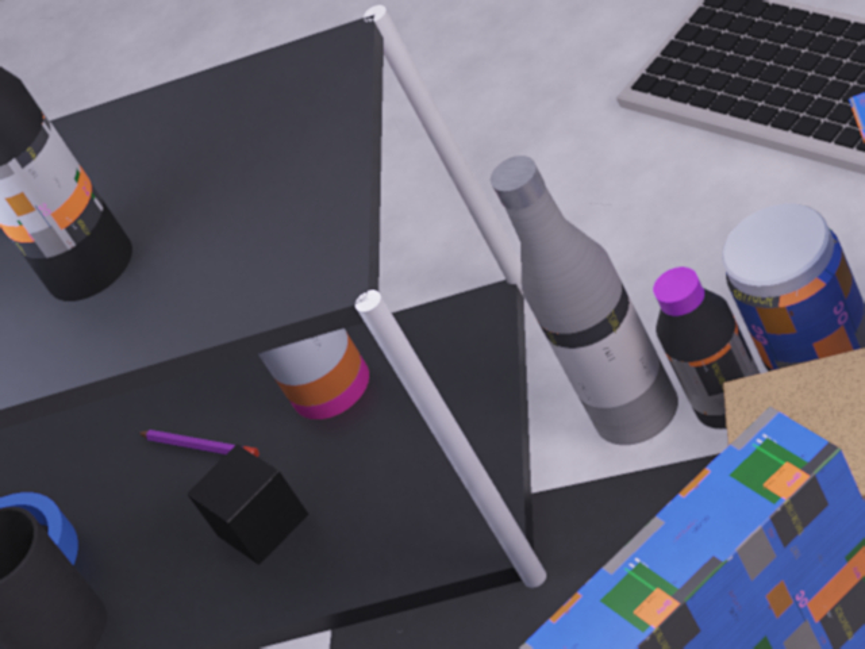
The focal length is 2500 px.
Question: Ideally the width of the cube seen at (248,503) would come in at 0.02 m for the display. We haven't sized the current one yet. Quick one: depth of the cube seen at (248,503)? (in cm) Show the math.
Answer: Actual size ≈ 6.8 cm
Edge pixels: (213, 468), (283, 538)
Apparent size = √((283 - 213)² + (538 - 468)²) = 99 px
Depth = focal length · actual size / apparent size = 2500 · 6.8 / 99 = 171.7 cm
